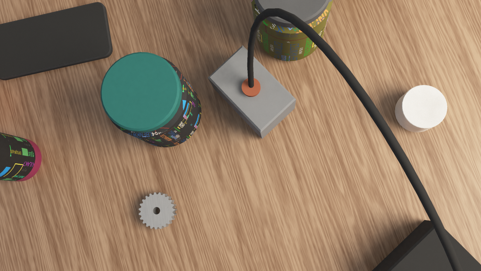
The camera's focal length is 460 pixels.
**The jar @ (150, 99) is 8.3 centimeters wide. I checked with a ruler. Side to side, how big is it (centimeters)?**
8.3

